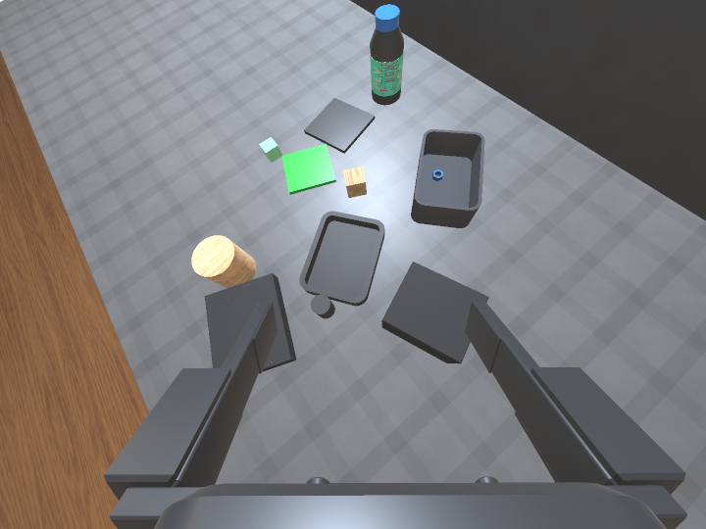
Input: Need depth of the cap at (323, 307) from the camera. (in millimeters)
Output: Roughly 286 mm.
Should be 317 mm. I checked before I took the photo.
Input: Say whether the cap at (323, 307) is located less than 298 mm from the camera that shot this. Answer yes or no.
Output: No.
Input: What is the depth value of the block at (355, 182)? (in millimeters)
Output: Roughly 380 mm.
